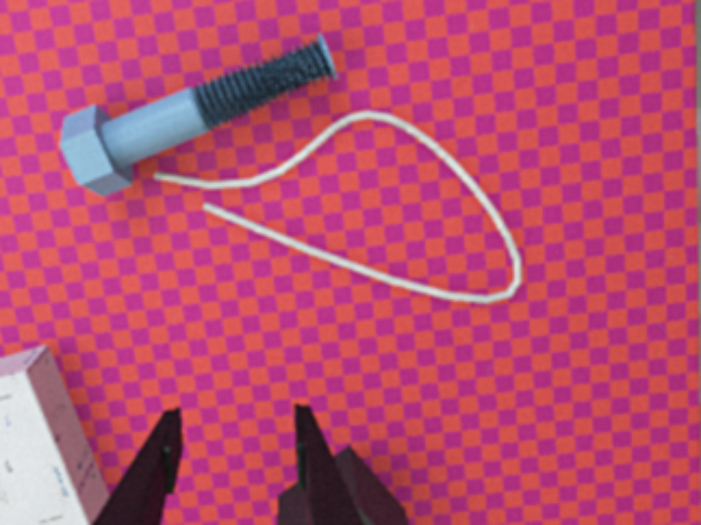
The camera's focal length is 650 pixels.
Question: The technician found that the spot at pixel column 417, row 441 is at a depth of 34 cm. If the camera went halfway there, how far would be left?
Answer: 17 cm

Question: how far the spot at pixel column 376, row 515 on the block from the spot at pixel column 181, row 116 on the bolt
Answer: Around 19.5 cm

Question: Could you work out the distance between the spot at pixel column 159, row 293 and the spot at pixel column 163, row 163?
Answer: Around 6.3 cm

